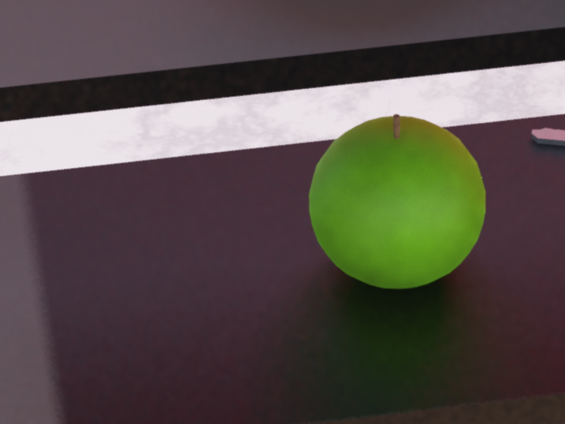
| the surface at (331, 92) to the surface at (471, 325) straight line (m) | 1.76 |
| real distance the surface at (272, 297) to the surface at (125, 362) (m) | 0.07 |
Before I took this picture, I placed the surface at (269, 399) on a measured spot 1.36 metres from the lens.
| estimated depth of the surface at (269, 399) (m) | 1.36 |
